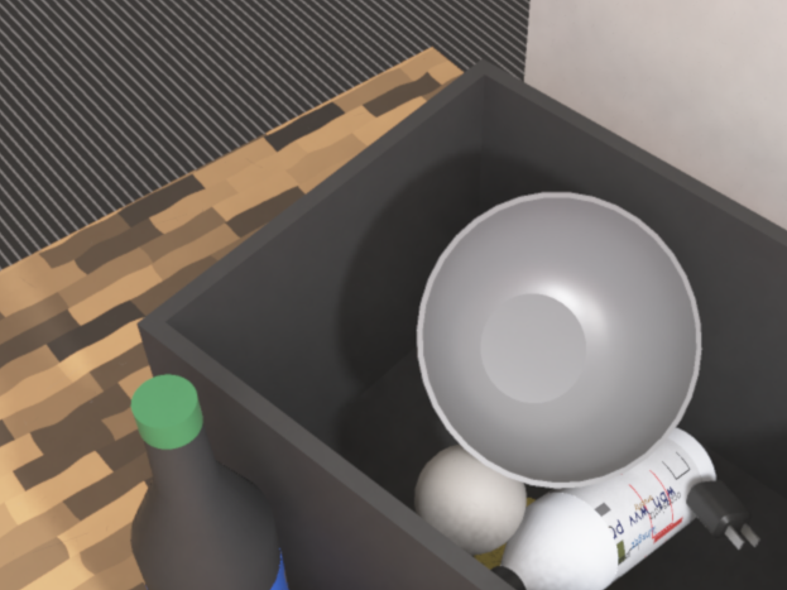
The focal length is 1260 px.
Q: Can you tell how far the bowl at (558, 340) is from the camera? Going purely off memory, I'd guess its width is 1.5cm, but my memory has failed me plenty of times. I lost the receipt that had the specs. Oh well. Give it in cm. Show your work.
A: Physical span ~ 16.5 cm
Opposite edges: (417, 339), (700, 339)
Apparent span = 700 - 417 = 283 px
Depth = focal length * physical span / apparent span = 1260 * 16.5 / 283 = 73.5 cm
